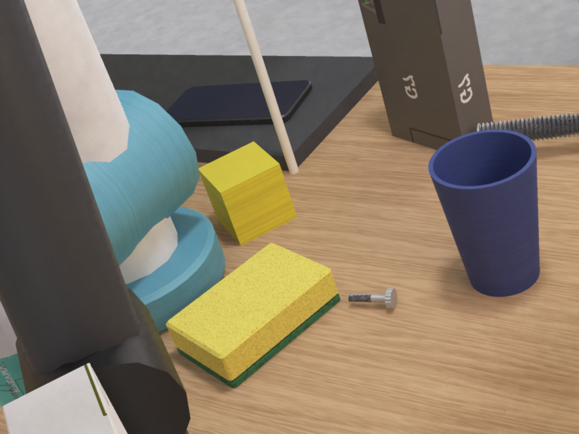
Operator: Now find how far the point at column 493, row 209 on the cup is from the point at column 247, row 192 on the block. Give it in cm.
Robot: 23.1
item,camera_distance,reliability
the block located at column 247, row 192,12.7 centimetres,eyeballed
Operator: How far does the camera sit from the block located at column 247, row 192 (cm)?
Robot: 74.8
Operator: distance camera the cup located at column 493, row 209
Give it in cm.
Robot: 57.9
